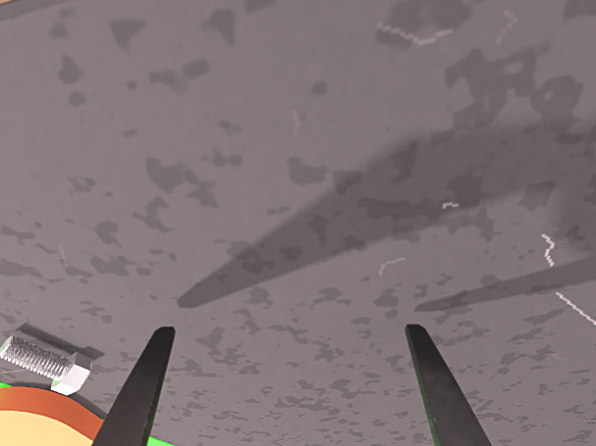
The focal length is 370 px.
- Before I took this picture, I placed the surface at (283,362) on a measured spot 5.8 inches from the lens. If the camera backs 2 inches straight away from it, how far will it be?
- 7.8 inches
